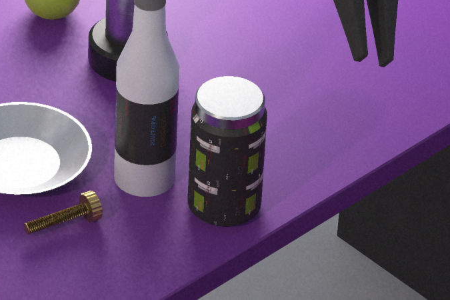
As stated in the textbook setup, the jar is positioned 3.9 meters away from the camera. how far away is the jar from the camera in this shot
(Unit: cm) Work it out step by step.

Depth ≈ 390.0 cm, as given
There's nothing to calculate: the depth is 390.0 cm.
